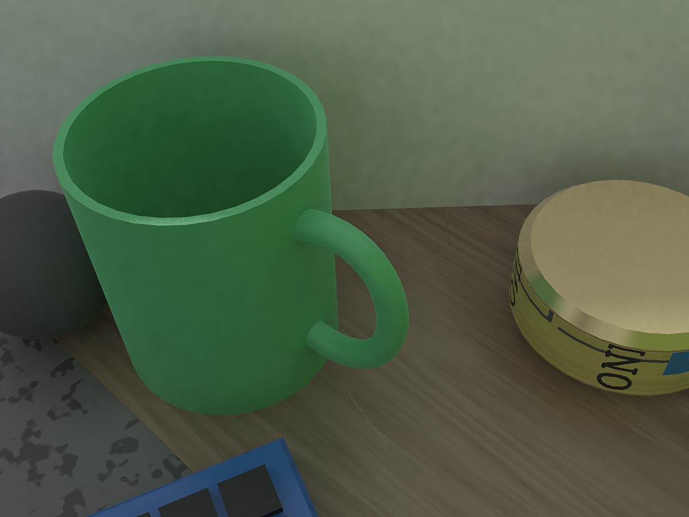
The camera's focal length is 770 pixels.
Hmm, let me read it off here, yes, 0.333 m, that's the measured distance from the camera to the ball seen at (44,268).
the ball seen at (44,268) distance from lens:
0.333 m.
